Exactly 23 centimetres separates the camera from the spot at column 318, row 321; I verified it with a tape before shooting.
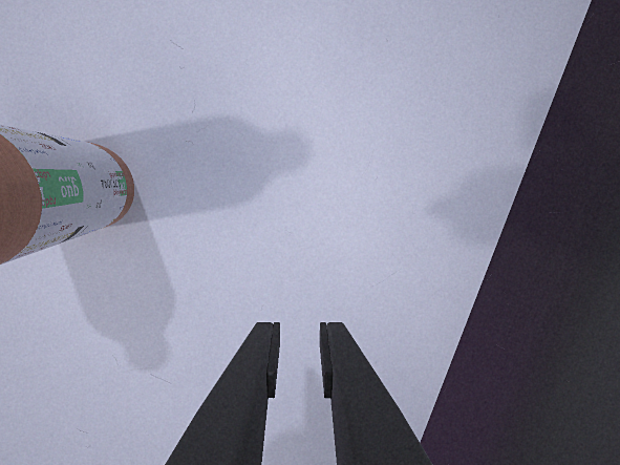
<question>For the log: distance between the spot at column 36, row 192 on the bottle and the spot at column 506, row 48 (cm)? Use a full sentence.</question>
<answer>The straight-line distance between the spot at column 36, row 192 on the bottle and the spot at column 506, row 48 is 28.4 cm.</answer>
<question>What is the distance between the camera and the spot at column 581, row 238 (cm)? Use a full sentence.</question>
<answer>The spot at column 581, row 238 sits 24.5 cm from the camera.</answer>
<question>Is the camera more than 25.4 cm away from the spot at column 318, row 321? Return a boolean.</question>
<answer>False</answer>
